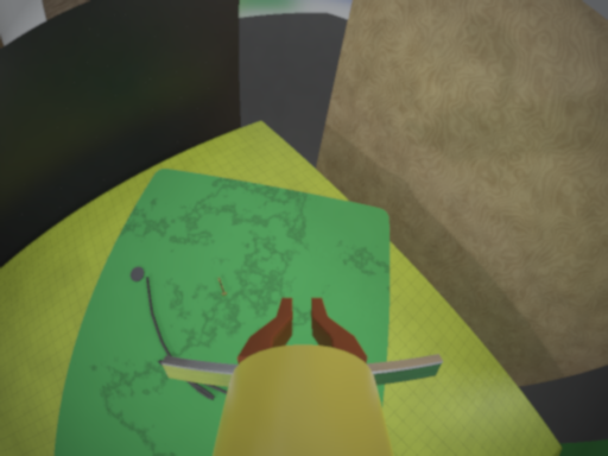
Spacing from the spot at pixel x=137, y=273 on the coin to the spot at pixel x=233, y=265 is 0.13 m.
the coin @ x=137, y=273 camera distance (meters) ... 0.283
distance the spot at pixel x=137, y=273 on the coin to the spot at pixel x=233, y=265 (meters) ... 0.13
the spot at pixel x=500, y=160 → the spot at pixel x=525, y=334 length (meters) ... 0.399
